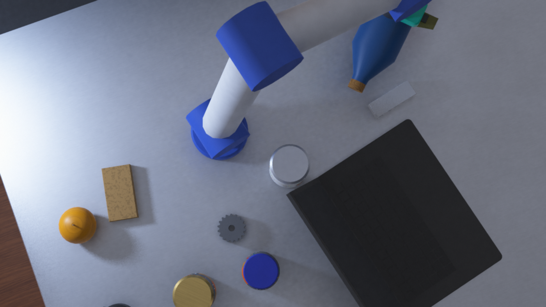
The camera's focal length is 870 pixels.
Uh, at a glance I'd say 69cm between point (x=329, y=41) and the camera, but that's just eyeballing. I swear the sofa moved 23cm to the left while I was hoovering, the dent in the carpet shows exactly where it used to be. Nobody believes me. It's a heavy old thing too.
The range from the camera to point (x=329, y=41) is 172.7cm.
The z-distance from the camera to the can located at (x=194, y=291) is 156.4cm.
